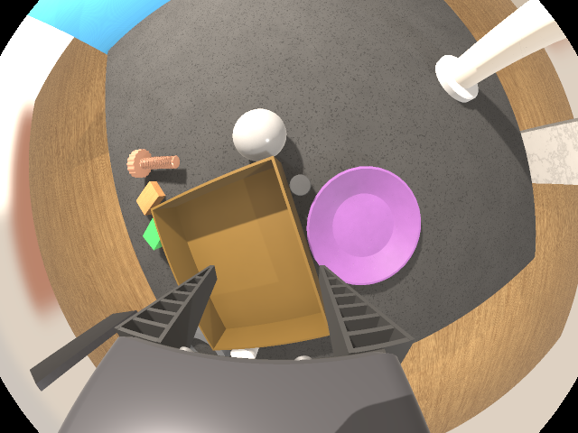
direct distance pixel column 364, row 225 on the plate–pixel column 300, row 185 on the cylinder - 106 millimeters
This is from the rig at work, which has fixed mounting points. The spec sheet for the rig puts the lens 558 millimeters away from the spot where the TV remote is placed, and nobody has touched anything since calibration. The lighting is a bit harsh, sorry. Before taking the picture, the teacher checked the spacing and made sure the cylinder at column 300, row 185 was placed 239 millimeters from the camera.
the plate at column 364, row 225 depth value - 269 millimeters
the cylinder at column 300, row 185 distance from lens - 239 millimeters
